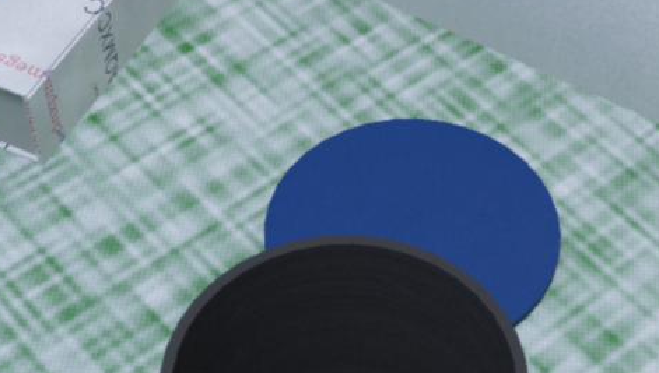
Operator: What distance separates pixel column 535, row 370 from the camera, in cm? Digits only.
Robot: 52.1
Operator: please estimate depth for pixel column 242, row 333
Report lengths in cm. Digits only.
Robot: 43.9
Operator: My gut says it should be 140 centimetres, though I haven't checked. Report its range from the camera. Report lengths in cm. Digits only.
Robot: 43.9
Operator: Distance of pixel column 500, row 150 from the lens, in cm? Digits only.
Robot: 57.3
